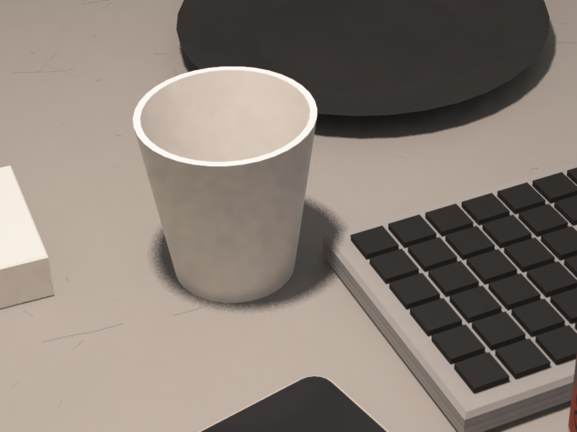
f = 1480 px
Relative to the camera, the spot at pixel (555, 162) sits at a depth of 73.4 centimetres.
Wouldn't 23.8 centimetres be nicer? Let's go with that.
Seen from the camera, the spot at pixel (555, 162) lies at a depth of 73.4 centimetres.
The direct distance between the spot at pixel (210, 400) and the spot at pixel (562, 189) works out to 20 centimetres.
